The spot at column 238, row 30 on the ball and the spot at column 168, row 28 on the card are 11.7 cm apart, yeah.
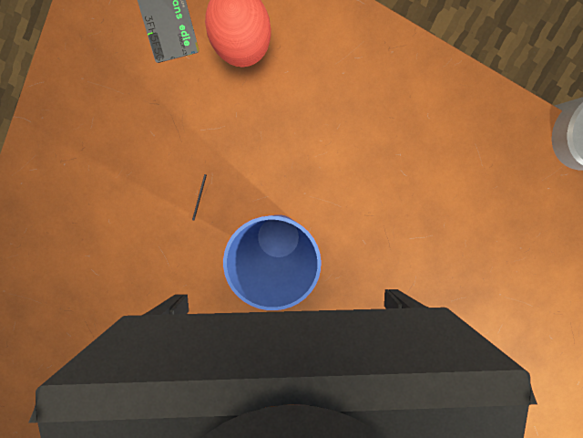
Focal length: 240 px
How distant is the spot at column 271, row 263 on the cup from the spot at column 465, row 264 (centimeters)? 25.9 cm
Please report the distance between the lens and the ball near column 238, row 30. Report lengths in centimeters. 22.9 cm
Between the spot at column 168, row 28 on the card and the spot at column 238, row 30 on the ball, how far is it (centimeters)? 11.7 cm
